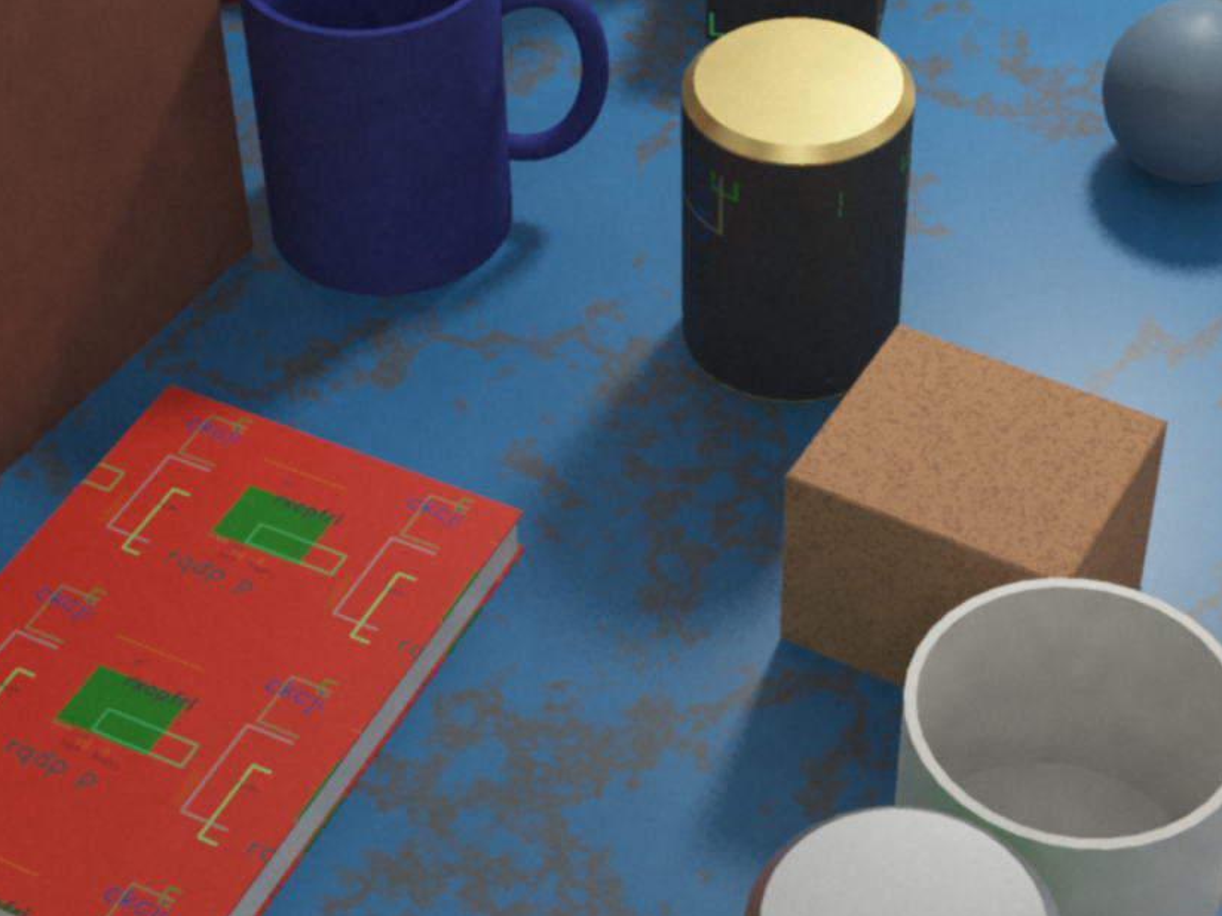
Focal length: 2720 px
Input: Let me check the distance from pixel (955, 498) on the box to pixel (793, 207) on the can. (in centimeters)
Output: In the real scene, pixel (955, 498) on the box and pixel (793, 207) on the can are separated by 11.8 cm, point to point.
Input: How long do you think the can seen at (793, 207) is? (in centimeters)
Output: The overall length of the can seen at (793, 207) works out to 12.6 cm.
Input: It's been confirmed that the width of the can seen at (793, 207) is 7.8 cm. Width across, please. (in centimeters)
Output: In reality, the can seen at (793, 207) is 7.8 cm wide.
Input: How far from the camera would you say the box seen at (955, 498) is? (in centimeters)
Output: The distance between the lens and the box seen at (955, 498) is 84.6 cm.
